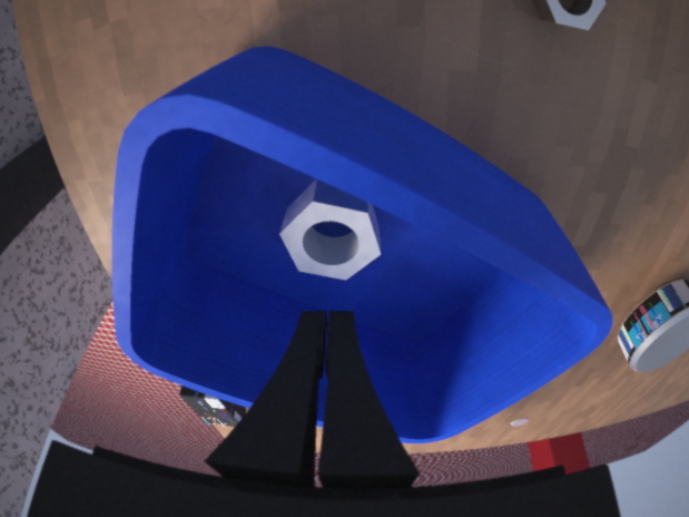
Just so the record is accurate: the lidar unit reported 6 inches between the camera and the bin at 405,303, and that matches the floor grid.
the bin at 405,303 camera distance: 6 inches
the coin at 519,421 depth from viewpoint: 10 inches
